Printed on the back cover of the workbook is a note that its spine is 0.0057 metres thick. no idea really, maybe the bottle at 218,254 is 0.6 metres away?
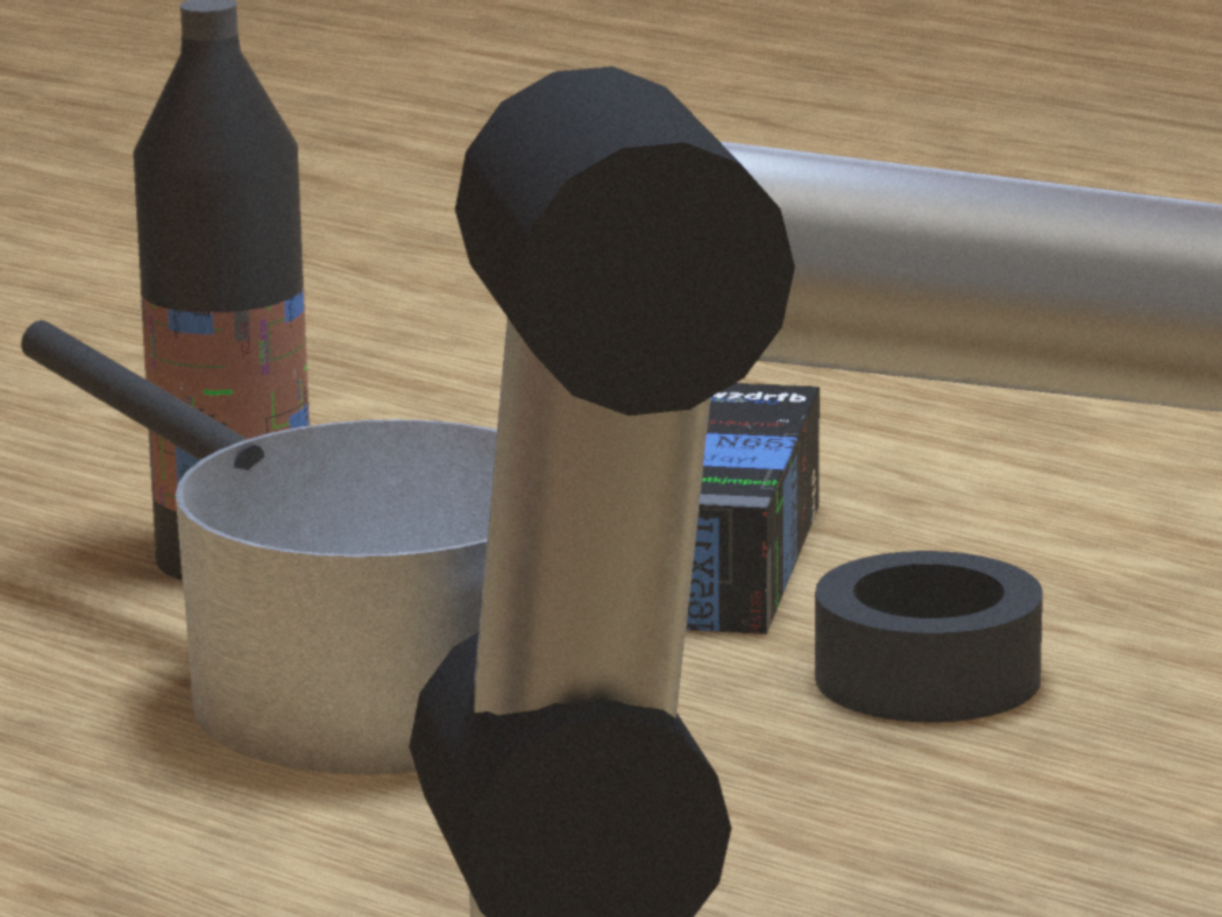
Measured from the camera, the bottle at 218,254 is 2.4 metres away.
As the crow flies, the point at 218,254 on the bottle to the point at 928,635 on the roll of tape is 0.4 metres.
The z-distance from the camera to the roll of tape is 2.2 metres.
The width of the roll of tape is 0.1 metres.
